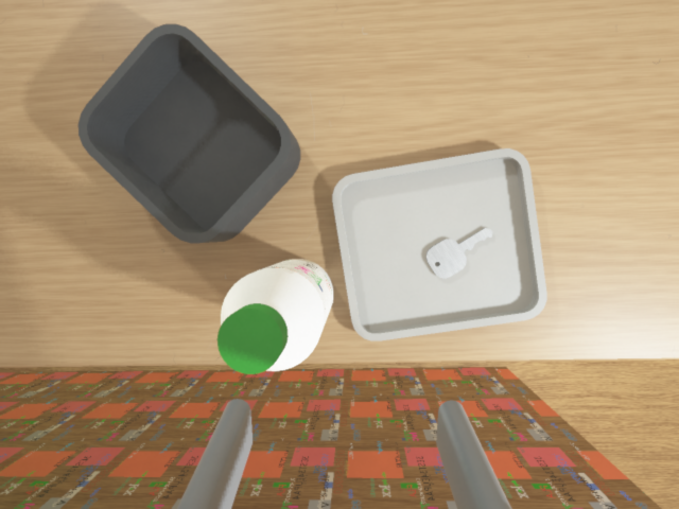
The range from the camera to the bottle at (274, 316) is 17.1 centimeters.
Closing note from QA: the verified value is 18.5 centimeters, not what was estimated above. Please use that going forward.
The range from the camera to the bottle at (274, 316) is 18.5 centimeters.
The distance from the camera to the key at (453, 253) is 31 centimeters.
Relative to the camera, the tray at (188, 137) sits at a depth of 32 centimeters.
